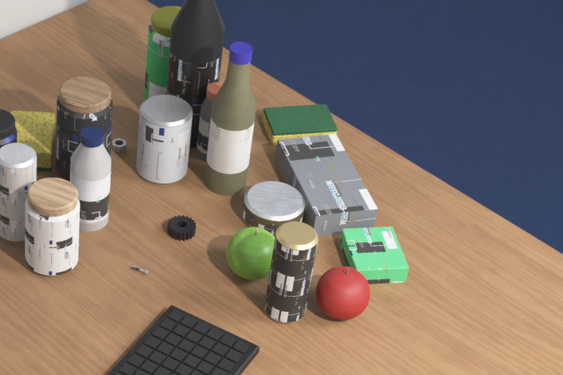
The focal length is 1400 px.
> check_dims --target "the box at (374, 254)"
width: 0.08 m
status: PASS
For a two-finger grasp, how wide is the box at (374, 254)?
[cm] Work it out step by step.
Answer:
Actual span = 8.0 cm (given)
No estimate is needed, so the answer is 8.0 cm.
